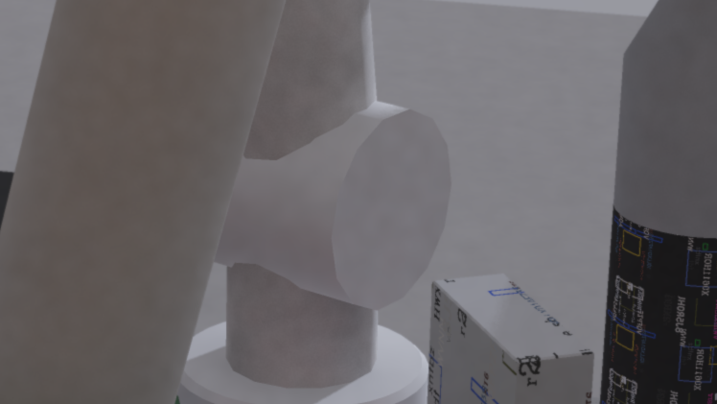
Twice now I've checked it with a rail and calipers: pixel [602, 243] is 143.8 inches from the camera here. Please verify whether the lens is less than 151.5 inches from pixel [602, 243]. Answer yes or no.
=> Yes.
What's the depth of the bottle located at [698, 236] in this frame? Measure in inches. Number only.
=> 39.9
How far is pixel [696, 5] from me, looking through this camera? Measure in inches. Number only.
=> 39.3
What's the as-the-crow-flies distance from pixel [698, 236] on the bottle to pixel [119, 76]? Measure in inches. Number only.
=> 15.2
